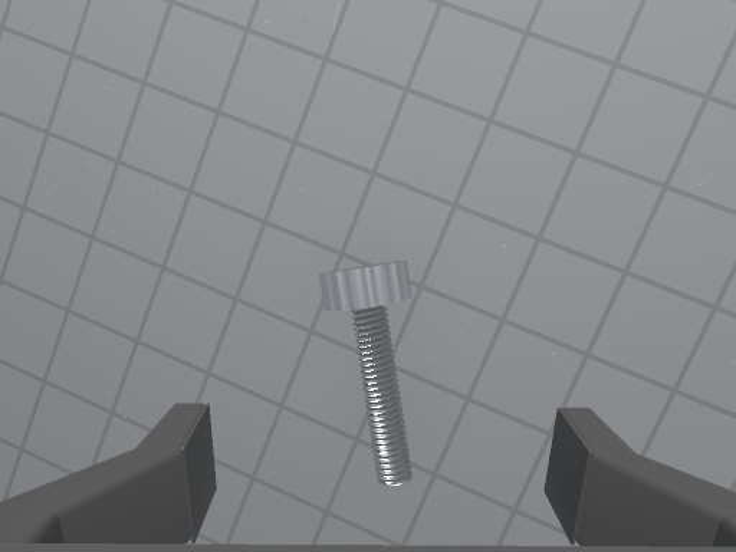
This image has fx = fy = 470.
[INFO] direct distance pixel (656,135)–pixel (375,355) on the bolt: 0.19 m.
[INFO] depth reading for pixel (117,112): 0.29 m.
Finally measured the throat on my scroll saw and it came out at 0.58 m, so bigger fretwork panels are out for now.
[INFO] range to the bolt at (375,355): 0.25 m.
